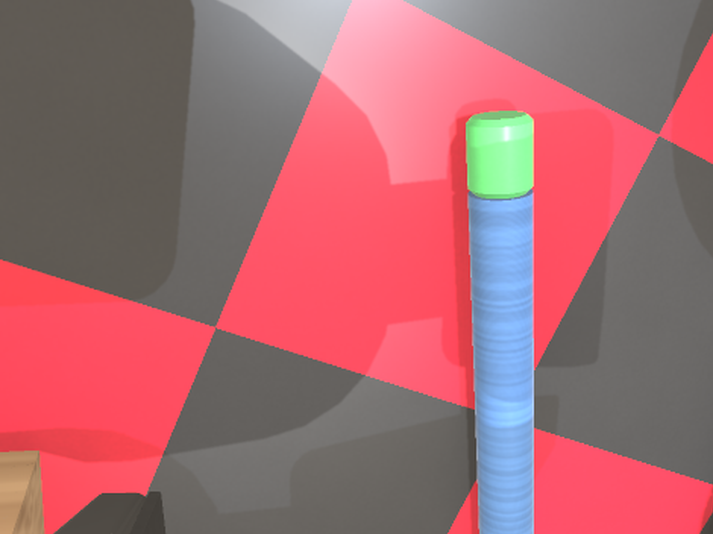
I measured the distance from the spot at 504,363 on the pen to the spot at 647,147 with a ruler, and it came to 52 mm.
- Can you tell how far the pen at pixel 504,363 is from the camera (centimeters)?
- around 14 cm
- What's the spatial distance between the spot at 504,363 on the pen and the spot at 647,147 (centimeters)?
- 5.2 cm
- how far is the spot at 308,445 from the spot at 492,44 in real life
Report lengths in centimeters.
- around 8.6 cm
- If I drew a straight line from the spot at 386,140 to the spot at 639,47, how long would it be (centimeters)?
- around 5.2 cm
